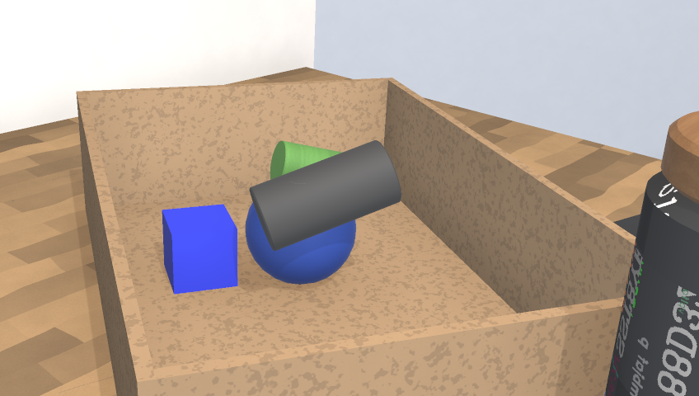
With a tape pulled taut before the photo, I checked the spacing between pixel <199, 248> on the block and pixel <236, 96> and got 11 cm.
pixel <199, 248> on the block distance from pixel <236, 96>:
11 cm
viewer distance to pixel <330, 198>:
30 cm
